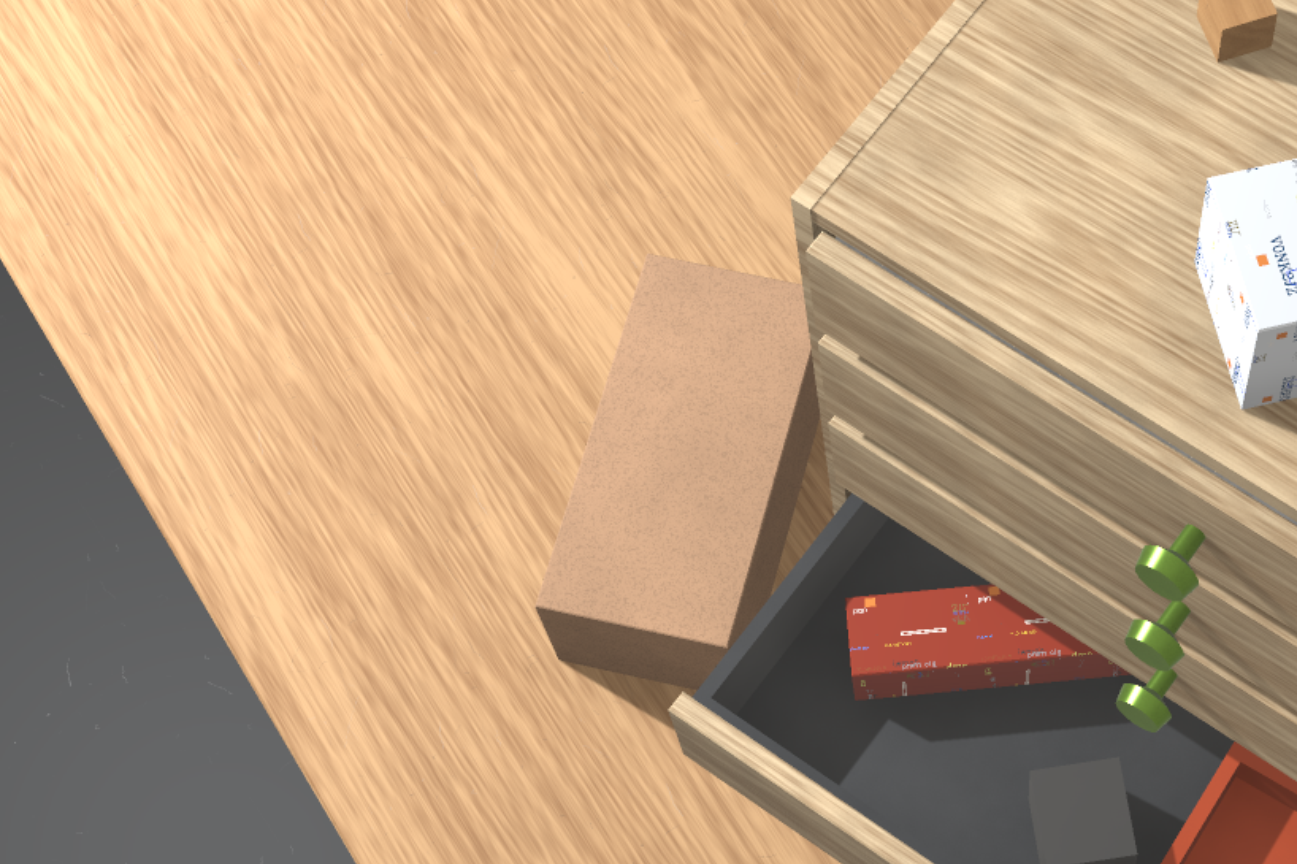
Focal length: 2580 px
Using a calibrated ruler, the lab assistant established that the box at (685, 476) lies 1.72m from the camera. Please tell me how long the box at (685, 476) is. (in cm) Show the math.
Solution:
Depth ≈ 172.0 cm (given)
Edge pixels: (629, 675), (755, 276)
Size in the image = √((755 - 629)² + (675 - 276)²) = 418 px
Physical size = depth · size in the image / focal length = 172.0 · 418 / 2580 = 27.9 cm
